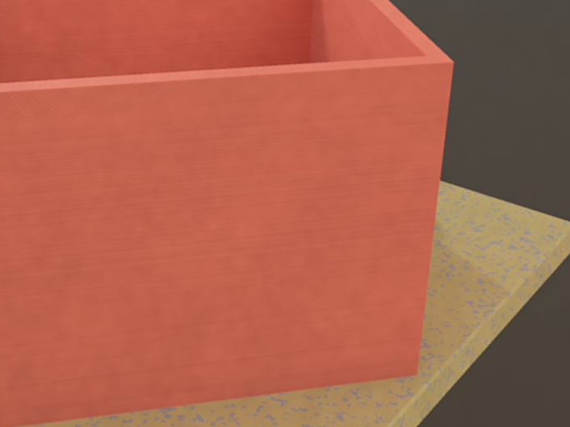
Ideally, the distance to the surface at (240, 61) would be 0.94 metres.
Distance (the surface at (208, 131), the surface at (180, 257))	0.081 metres
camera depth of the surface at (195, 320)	0.625 metres
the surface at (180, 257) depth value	0.601 metres
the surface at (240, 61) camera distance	0.819 metres
